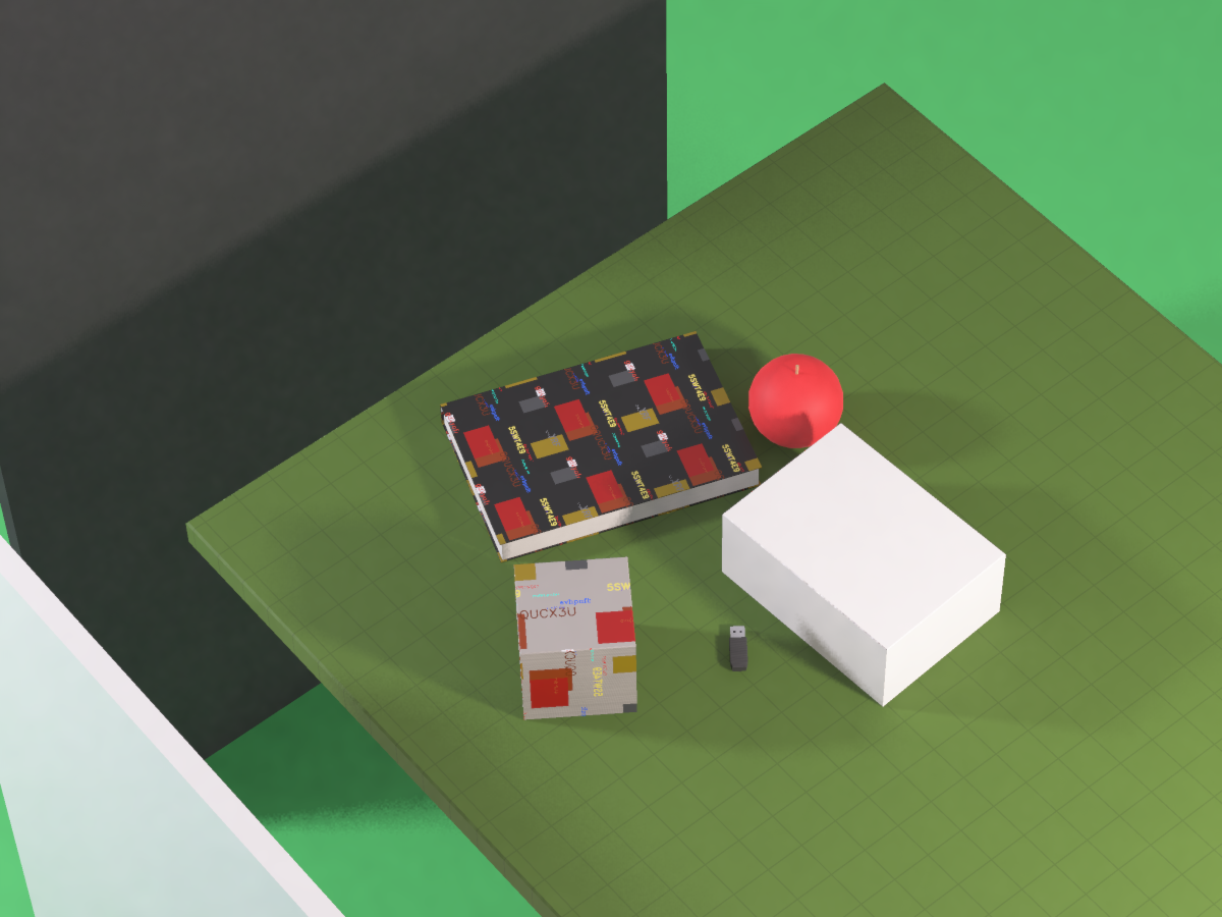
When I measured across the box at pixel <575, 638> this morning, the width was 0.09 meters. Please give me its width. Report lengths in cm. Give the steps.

True size ≈ 9.0 cm (given)
So the width is 9.0 cm.
